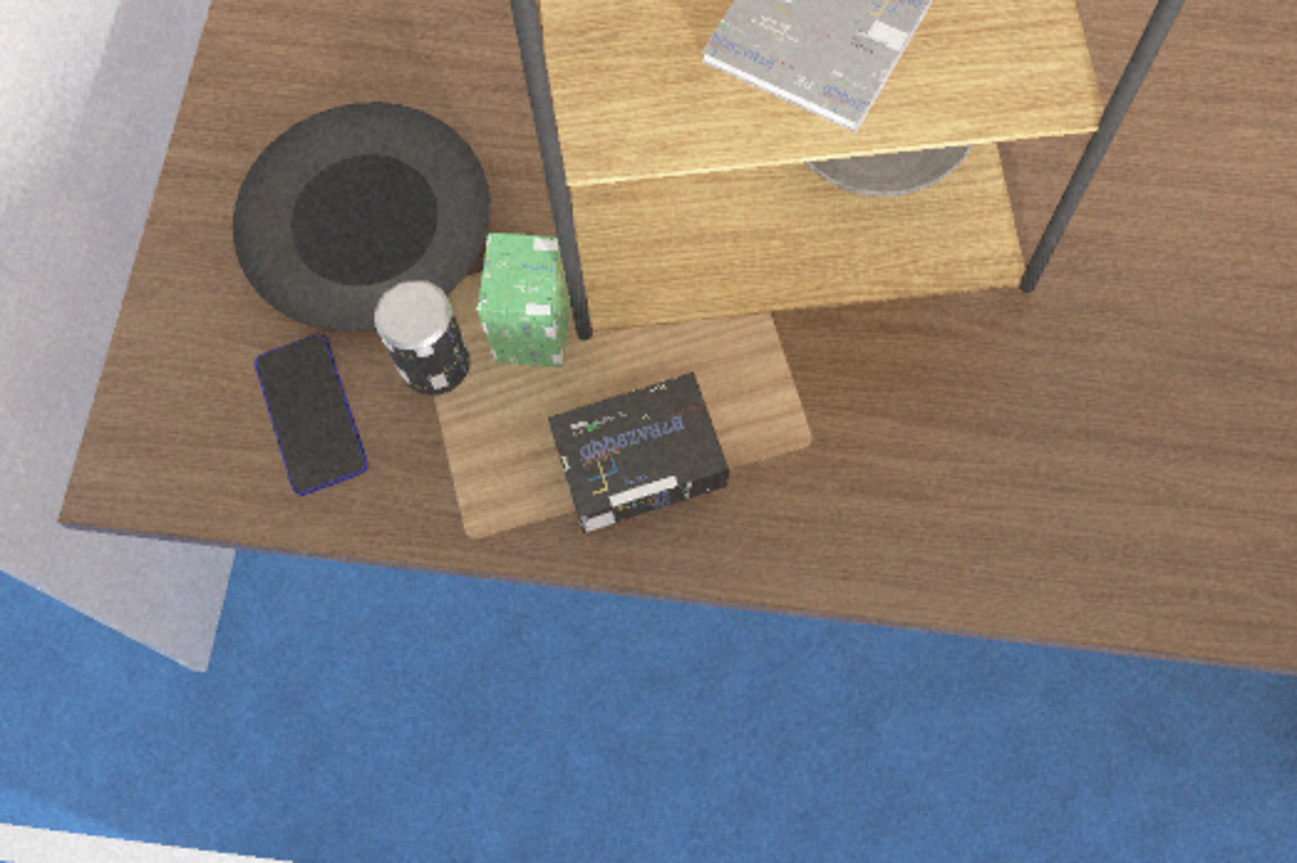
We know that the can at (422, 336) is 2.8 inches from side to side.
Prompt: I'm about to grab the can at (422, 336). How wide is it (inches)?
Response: 2.8

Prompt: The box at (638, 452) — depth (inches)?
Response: 56.4

